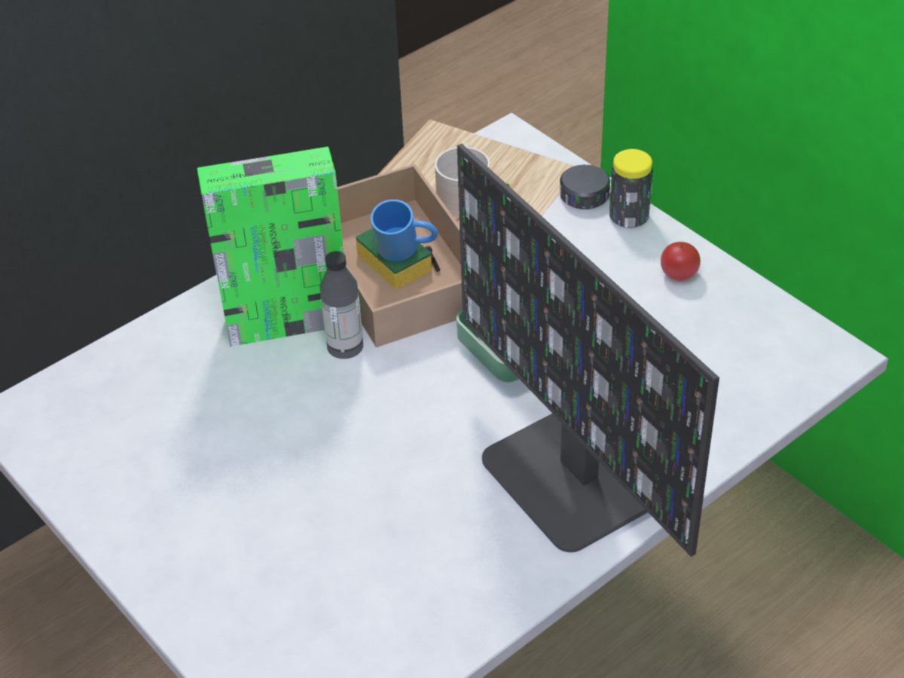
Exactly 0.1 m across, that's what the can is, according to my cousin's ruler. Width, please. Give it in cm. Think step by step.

Physical size = 10.0 cm (from the question)
So the width is 10.0 cm.
